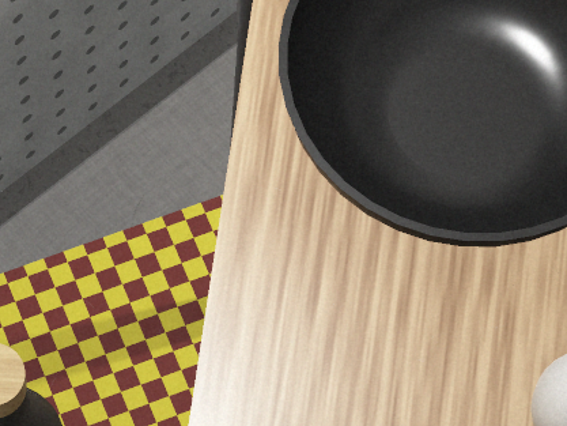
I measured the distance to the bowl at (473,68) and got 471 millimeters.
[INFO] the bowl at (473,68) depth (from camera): 471 millimeters.
